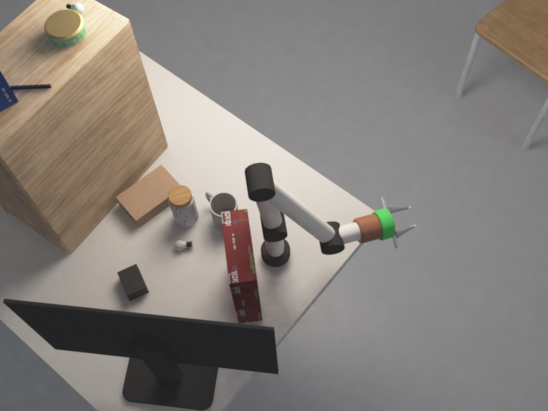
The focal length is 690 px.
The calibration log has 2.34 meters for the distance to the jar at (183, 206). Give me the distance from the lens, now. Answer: 2.34 meters
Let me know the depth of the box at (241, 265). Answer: 2.01 meters
